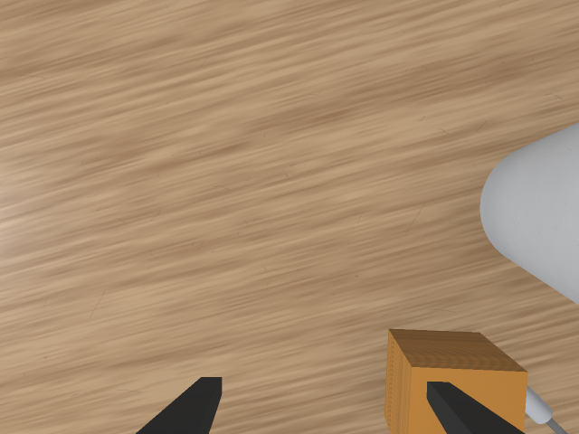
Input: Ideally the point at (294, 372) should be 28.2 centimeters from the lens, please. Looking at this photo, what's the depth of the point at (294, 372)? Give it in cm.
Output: ~21.7cm.
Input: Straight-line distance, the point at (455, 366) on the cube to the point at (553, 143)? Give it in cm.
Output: ~9.3cm.
